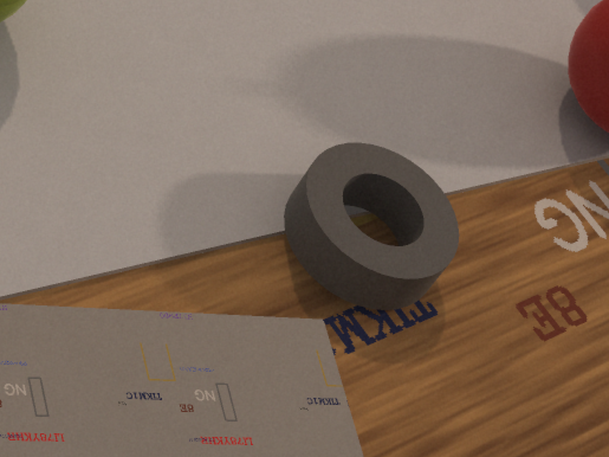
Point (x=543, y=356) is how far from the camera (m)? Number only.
0.773
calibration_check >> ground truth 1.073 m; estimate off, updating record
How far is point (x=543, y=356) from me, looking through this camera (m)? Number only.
1.073
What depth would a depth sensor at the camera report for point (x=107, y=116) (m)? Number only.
1.04
